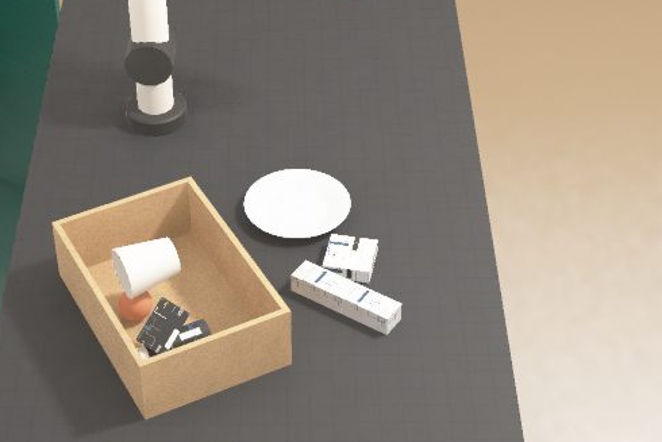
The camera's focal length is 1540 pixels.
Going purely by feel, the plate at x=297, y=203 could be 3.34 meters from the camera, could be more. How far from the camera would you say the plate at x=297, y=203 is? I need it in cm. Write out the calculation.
Actual span: about 18.8 cm
Edges: (245, 203), (349, 203)
Apparent span = 349 - 245 = 104 px
Distance = focal length * actual span / apparent span = 1540 * 18.8 / 104 = 278.4 cm
